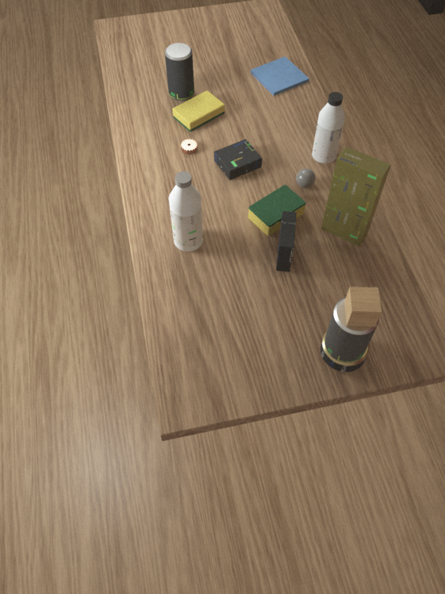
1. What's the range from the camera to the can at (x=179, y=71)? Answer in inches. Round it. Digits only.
53
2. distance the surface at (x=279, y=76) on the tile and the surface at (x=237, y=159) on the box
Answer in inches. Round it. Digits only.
14
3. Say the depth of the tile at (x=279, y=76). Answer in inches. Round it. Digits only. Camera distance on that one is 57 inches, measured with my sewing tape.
57
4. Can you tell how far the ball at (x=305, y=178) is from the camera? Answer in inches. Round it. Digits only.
48
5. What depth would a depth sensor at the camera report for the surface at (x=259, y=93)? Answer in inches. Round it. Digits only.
56
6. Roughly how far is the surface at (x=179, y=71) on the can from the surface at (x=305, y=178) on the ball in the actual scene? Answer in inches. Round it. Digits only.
16
